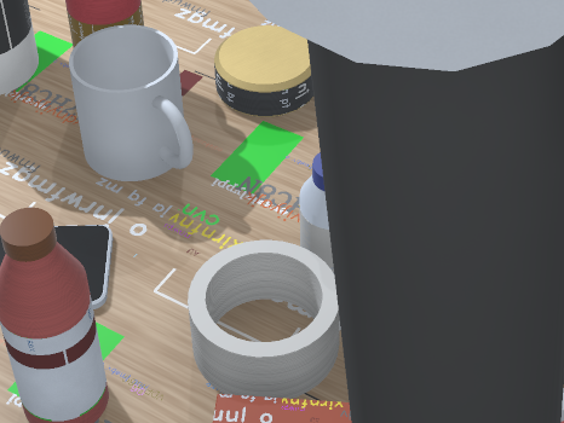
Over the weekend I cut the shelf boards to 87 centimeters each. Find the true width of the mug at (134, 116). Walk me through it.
Distance from the camera ~ 92.3 cm
Opposite edges: (78, 111), (180, 94)
Size in pixels = sqrt((180 - 78)**2 + (111 - 94)**2) = 103 px
Focal length ~ 1240 px
Physical size = distance from the camera * size in pixels / focal length = 92.3 * 103 / 1240 = 7.7 cm
